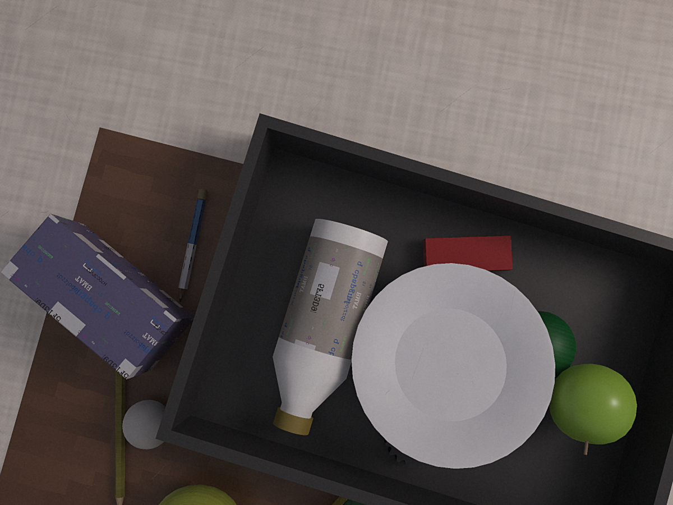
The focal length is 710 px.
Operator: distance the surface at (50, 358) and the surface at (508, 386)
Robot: About 386mm
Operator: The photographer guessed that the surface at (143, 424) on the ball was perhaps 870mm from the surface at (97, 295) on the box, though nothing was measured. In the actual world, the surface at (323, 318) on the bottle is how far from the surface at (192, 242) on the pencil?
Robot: About 144mm
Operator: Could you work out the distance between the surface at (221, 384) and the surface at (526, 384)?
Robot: About 253mm
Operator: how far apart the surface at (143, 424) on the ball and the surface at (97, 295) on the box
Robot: About 112mm
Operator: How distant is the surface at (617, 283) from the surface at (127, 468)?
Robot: About 449mm
